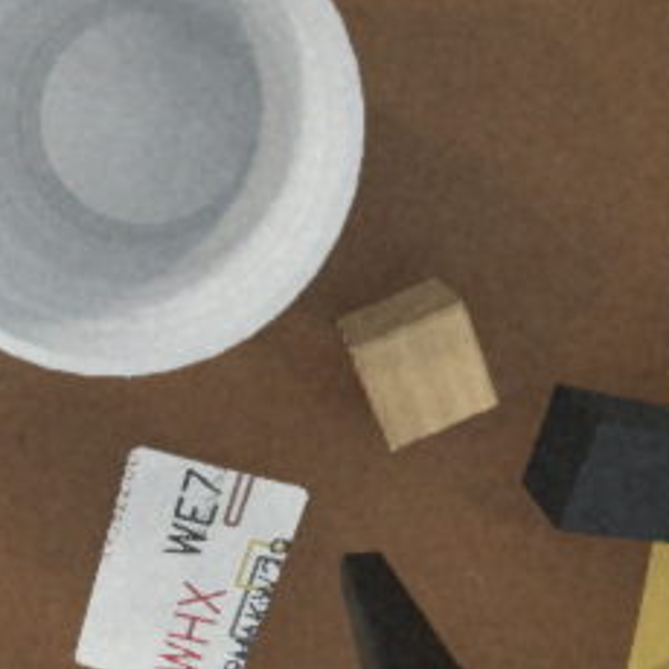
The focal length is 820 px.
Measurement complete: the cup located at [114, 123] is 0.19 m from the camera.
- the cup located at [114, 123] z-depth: 0.19 m
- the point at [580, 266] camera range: 0.22 m
